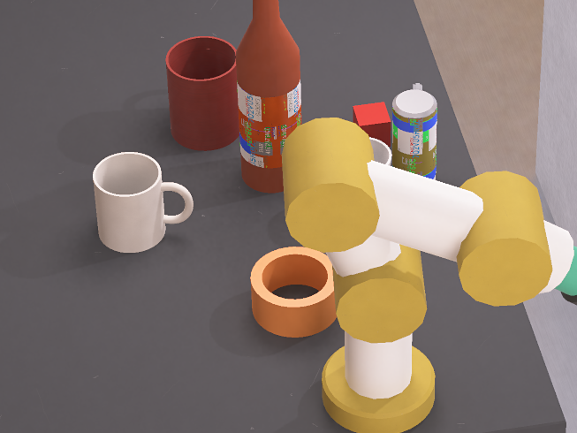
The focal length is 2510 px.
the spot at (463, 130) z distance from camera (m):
4.43
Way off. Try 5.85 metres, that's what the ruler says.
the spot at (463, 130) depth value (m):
5.85
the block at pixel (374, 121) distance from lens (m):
4.09
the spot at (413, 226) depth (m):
3.38
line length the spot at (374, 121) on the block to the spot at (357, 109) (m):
0.04
